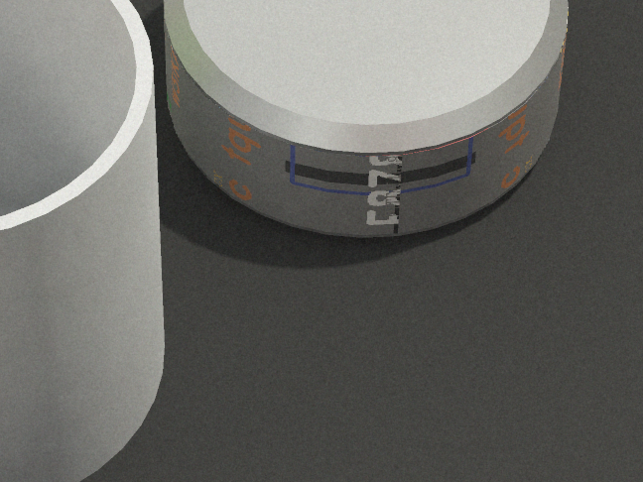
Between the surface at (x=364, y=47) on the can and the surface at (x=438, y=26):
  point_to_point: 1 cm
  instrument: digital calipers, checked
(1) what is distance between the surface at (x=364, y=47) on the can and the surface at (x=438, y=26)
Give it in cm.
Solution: 1 cm
